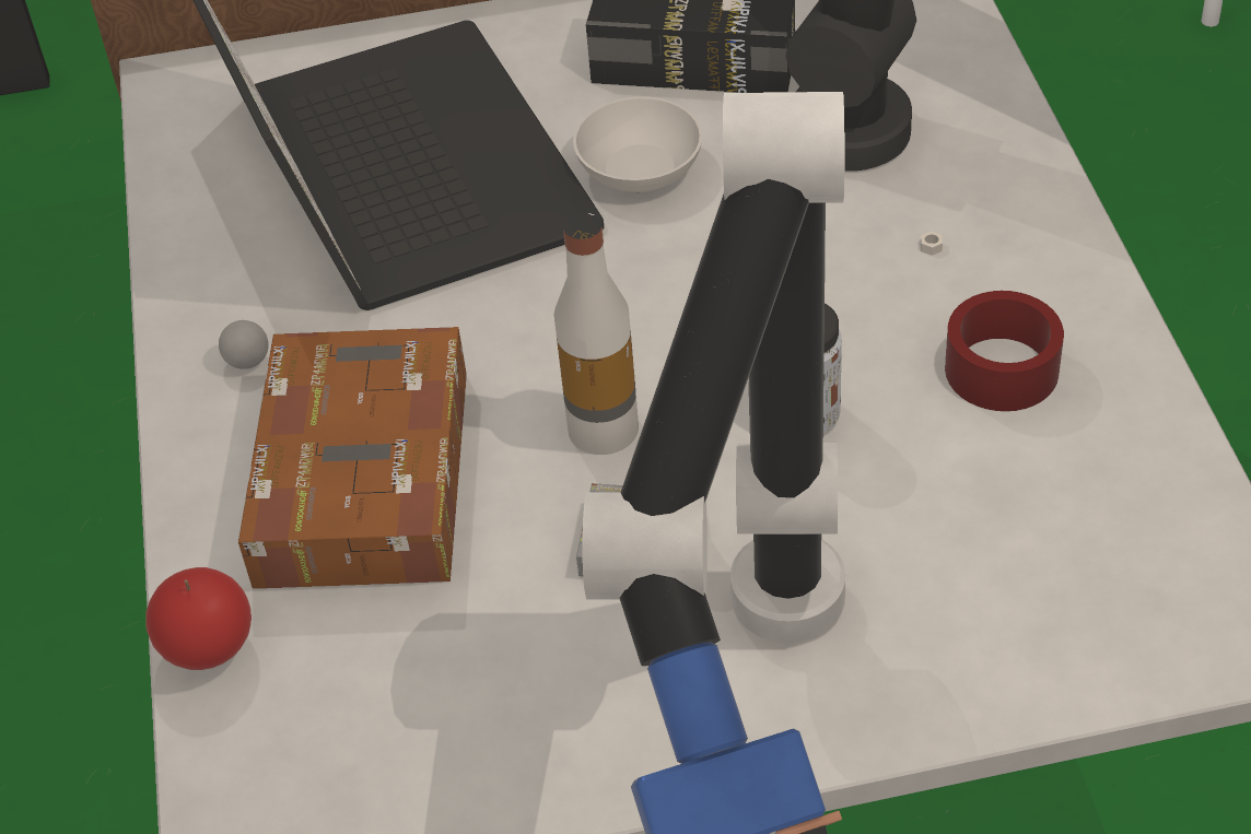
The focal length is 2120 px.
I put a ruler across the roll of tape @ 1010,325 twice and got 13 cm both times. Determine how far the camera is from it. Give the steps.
Real span = 13.0 cm (your figure)
Edges: (946, 345), (1061, 356)
Span in the image = √((1061 - 946)² + (356 - 345)²) = 116 px
Depth = focal length · real span / span in the image = 2120 · 13.0 / 116 = 237.6 cm
